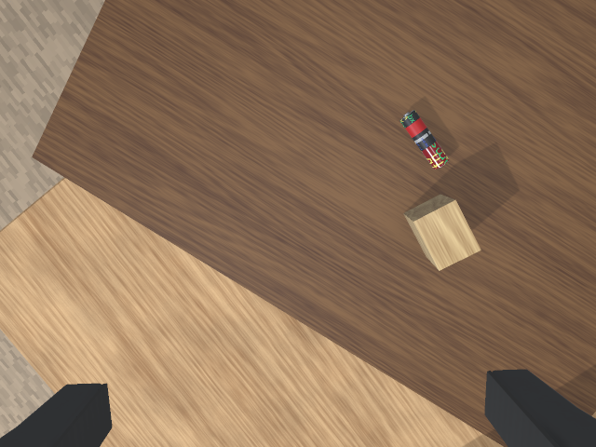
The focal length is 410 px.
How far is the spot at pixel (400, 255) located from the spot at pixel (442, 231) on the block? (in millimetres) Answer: 58
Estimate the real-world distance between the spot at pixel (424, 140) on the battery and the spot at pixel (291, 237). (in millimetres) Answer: 138
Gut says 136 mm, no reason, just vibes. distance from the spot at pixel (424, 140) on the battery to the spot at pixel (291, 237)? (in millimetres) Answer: 138
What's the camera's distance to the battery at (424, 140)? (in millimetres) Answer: 331
